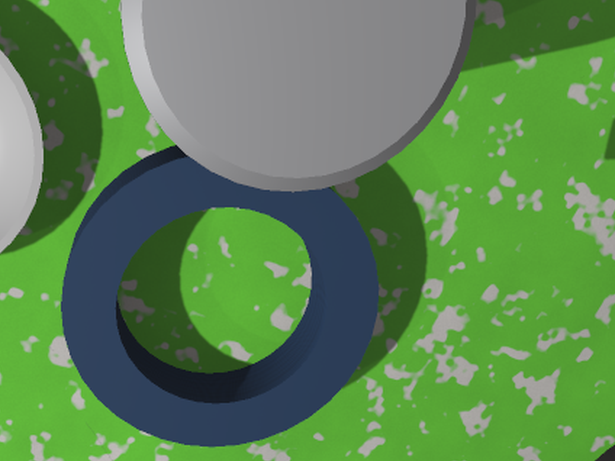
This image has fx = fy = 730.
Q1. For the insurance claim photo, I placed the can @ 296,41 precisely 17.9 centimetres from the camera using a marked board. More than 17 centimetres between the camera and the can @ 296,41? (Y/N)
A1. Y

